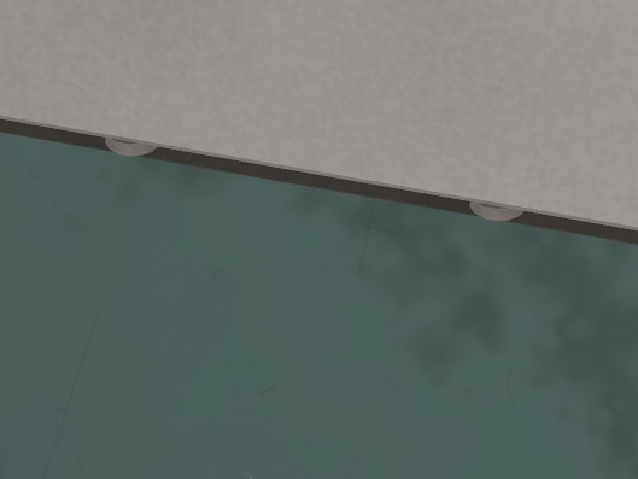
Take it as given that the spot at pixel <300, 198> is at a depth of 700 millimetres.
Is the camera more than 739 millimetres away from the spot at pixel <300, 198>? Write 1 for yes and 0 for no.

0

